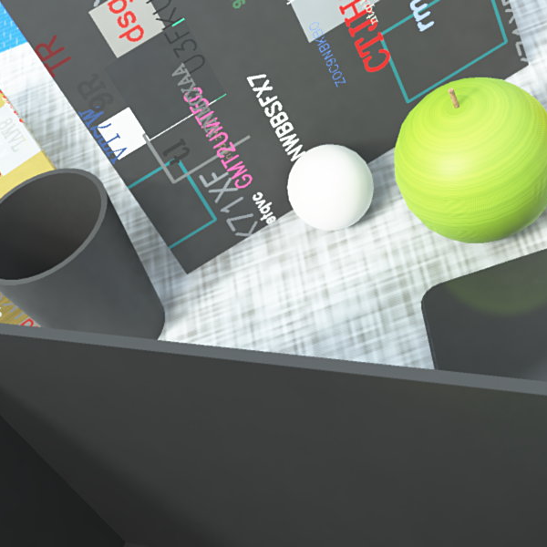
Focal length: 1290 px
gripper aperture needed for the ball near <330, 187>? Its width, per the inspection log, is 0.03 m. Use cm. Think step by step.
Physical span = 3.0 cm (your figure)
So the width is 3.0 cm.
